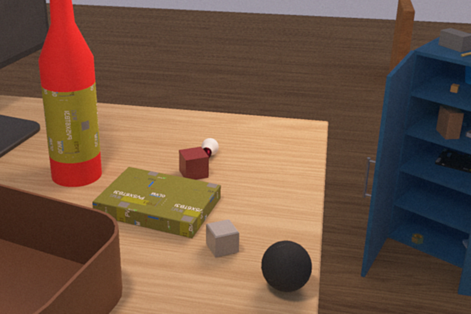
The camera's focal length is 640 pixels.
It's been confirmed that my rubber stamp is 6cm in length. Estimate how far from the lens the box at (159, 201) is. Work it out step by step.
Real span ≈ 15.1 cm
Opposite edges: (103, 191), (210, 212)
Apparent span = sqrt((210 - 103)^2 + (212 - 191)^2) = 109 px
Depth = focal length * real span / apparent span = 640 * 15.1 / 109 = 88.7 cm
